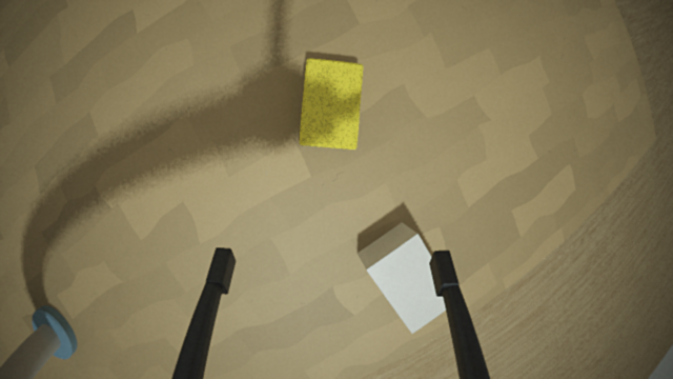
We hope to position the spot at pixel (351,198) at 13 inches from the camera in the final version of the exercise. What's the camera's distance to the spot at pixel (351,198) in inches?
13.1 inches
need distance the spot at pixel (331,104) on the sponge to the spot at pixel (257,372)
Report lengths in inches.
13.6 inches
